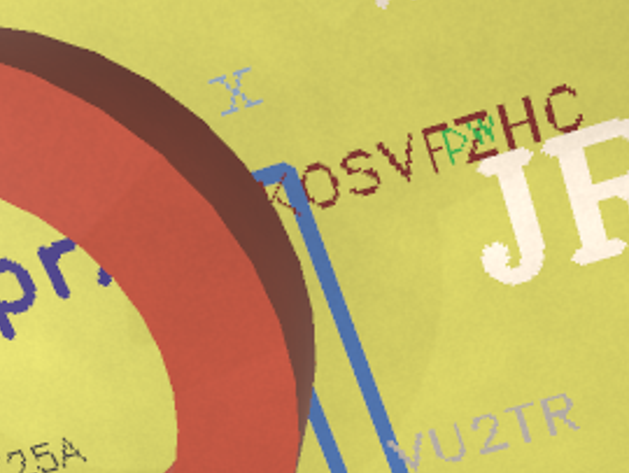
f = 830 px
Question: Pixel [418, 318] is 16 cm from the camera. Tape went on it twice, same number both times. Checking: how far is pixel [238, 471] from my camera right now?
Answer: 14.4 cm

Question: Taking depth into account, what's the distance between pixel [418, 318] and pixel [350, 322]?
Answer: 1.3 cm

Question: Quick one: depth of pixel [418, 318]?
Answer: 16 cm

